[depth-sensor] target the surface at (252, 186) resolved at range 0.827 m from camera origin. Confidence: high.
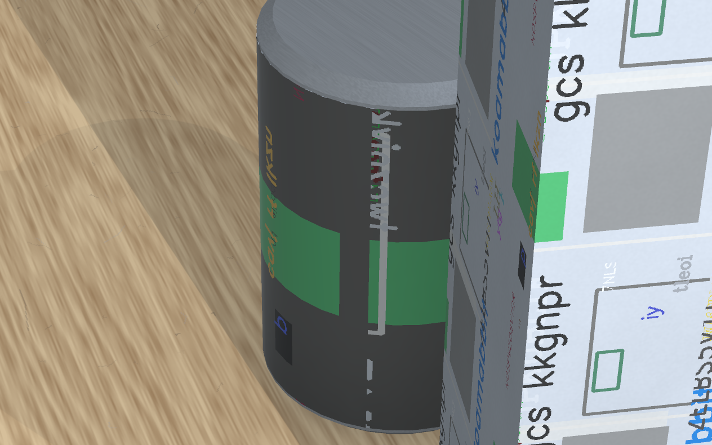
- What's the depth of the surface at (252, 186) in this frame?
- It's 0.827 m away.
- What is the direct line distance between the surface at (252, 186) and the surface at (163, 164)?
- It comes to 0.042 m.
